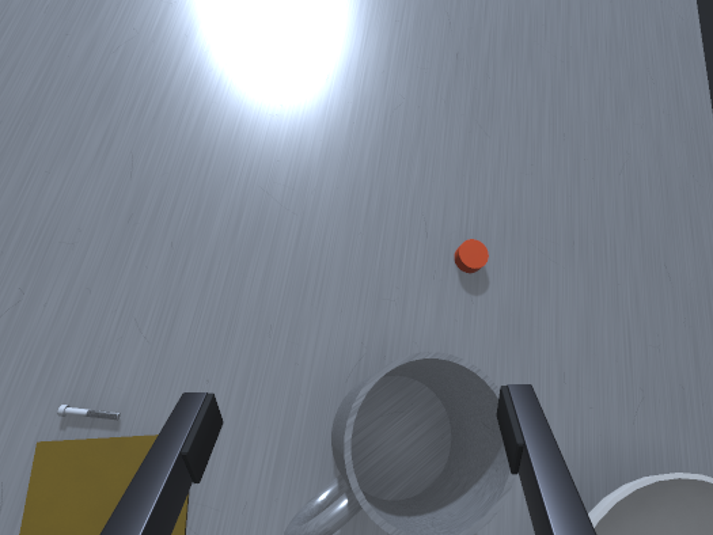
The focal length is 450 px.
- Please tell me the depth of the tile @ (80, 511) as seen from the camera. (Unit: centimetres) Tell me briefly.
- Estimated at 24.9 cm.
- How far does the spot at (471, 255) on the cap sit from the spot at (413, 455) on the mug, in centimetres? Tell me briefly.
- Looks like 13.8 cm.
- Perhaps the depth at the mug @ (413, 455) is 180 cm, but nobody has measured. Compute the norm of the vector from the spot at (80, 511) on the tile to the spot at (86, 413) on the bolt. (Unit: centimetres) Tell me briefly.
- ~4.9 cm
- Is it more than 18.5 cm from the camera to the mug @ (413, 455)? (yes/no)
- yes
